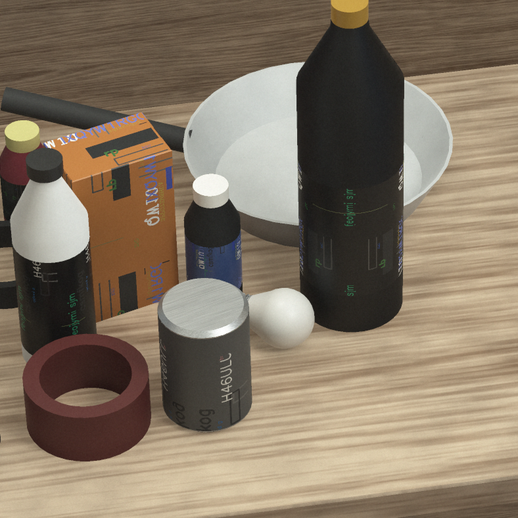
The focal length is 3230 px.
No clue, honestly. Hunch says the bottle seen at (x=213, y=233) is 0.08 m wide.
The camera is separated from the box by 2.7 m.
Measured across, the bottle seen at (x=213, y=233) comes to 0.05 m.
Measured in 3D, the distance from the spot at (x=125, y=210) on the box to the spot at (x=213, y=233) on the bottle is 0.08 m.
